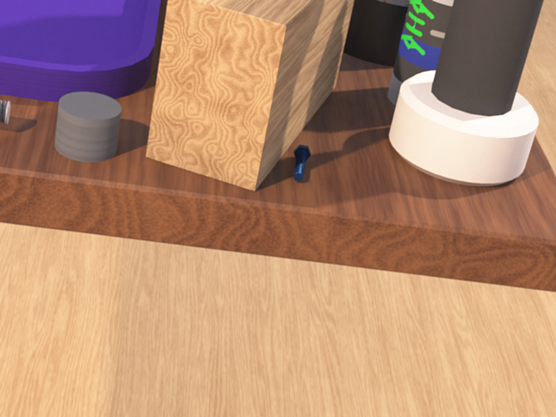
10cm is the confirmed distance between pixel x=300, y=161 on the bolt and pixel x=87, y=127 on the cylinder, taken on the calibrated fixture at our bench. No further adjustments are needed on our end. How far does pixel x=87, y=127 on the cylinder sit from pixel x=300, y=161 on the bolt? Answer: You said it's 10cm.
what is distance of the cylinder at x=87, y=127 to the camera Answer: That's 54.1cm.
